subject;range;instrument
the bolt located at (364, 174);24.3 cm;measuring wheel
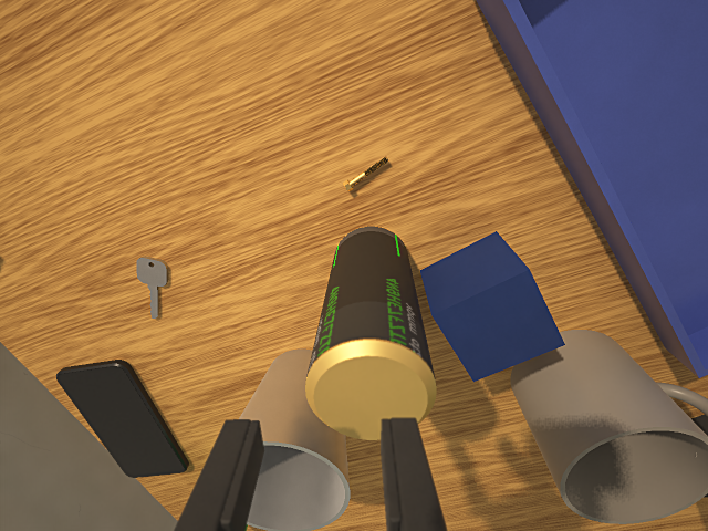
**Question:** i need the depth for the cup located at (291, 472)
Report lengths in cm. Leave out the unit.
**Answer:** 28.9

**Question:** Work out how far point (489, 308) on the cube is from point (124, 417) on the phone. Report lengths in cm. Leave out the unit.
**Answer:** 35.2

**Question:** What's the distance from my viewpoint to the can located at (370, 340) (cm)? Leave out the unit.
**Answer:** 14.2

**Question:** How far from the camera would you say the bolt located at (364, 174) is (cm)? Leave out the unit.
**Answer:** 24.3

